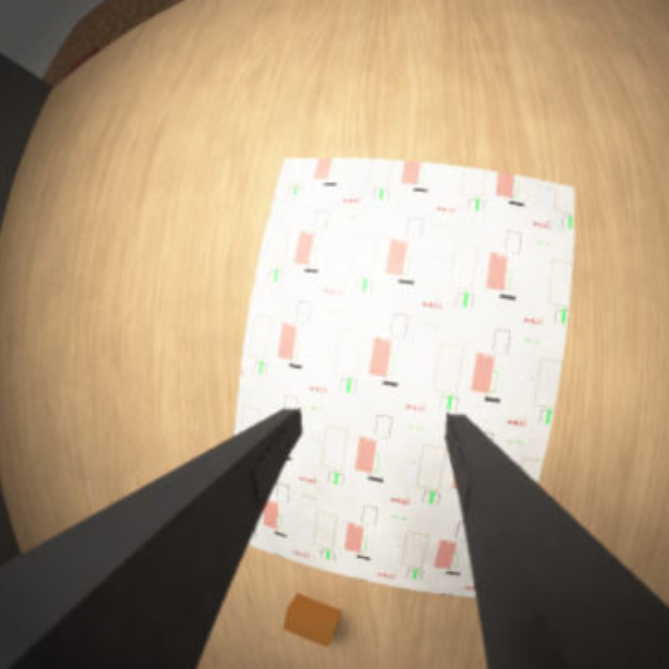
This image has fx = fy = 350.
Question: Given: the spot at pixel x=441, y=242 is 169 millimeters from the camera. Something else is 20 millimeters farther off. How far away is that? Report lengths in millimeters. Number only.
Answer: 189

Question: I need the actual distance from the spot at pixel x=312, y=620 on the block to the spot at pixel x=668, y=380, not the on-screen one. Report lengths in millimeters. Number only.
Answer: 253

